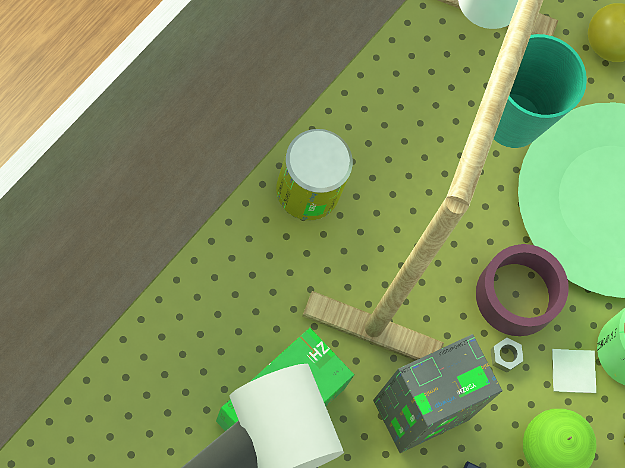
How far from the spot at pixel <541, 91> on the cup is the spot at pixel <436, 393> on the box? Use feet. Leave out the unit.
1.1

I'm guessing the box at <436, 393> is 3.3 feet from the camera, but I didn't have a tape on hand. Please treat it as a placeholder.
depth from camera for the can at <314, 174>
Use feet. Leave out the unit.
5.9

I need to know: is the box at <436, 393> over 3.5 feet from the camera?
yes

